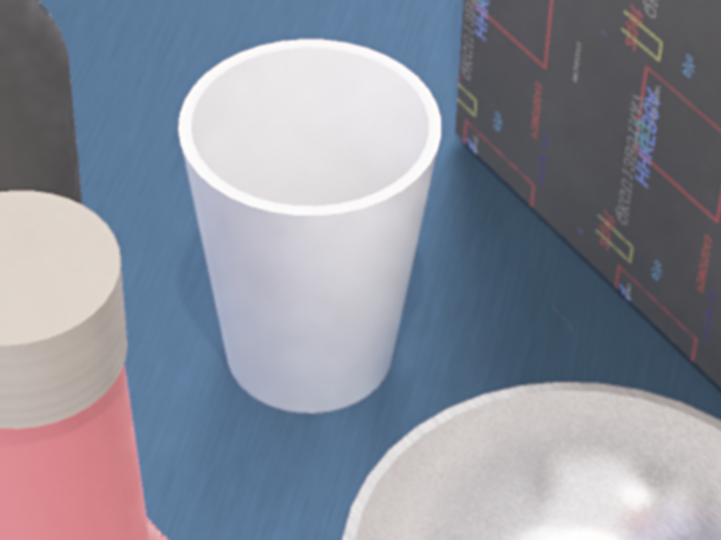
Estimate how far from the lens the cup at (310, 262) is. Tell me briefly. The distance between the lens and the cup at (310, 262) is 63.9 cm.
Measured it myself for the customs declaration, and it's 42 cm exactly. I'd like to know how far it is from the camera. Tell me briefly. In camera coordinates, the cup at (310, 262) has a depth of 42 cm.
